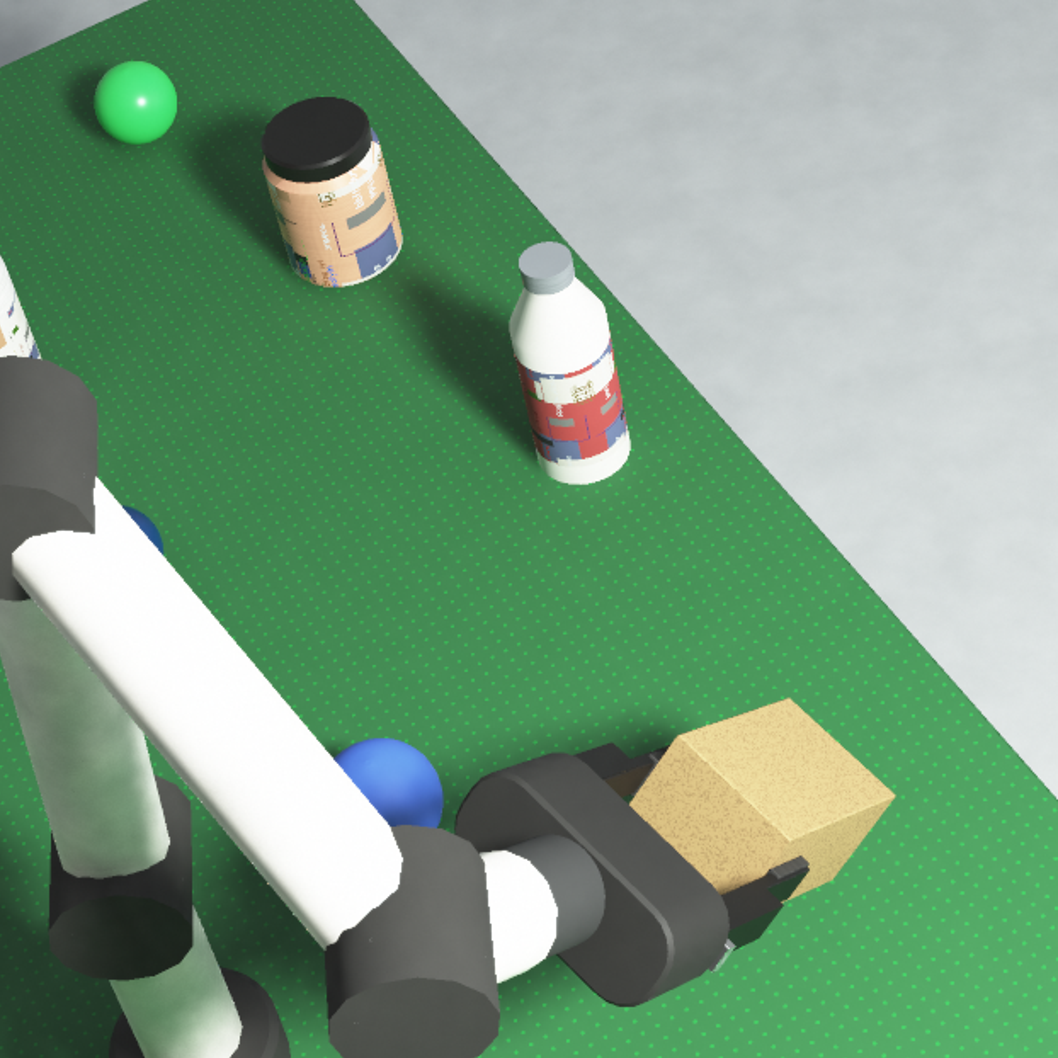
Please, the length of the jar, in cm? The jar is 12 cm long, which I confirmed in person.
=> 12 cm.
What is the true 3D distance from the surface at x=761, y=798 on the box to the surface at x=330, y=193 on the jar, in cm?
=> Roughly 62 cm.
